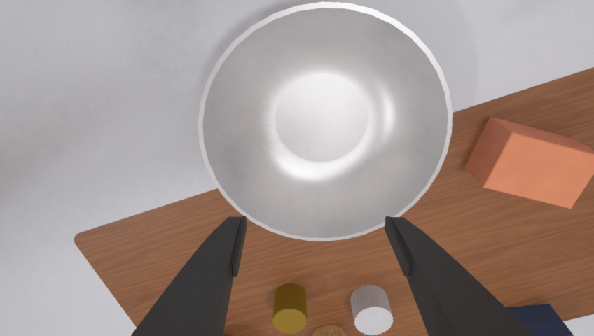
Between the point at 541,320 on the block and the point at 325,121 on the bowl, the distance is 27.6 centimeters.
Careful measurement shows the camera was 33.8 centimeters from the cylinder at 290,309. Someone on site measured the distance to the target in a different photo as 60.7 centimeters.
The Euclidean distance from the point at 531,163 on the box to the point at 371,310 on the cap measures 17.5 centimeters.
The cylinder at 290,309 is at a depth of 33.8 centimeters.
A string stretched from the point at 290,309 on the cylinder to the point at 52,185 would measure 22.2 centimeters.
